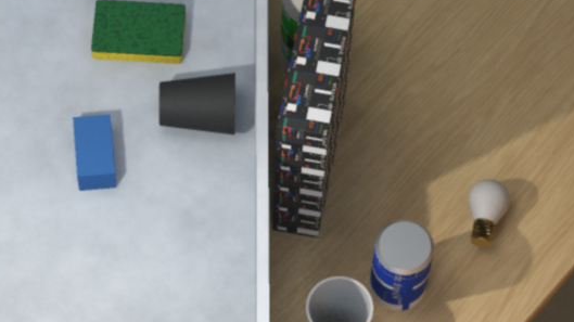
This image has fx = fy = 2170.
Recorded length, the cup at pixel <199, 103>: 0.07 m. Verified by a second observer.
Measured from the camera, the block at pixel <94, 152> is 1.98 m away.
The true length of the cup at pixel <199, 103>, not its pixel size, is 0.07 m.
